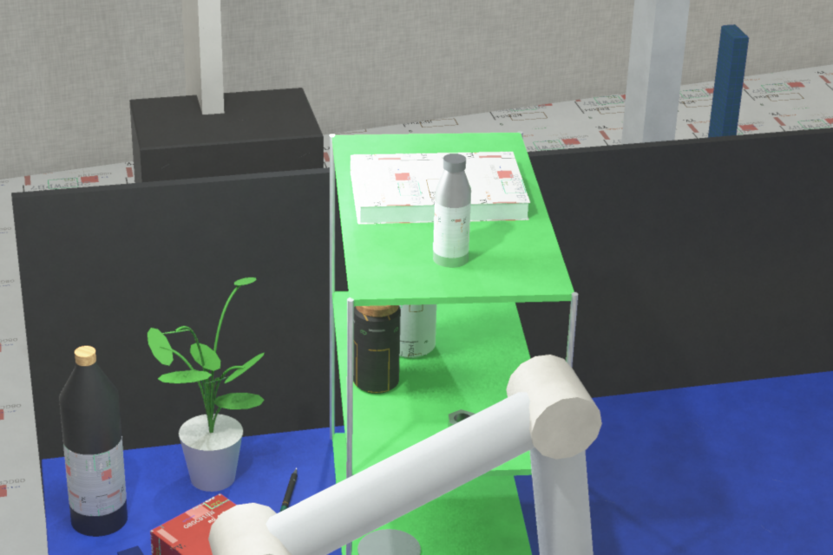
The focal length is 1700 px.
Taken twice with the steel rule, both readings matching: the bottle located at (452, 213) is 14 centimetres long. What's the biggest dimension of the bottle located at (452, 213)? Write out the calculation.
True size: about 14.0 cm (as stated)
No estimate is needed, so the answer is 14.0 cm.
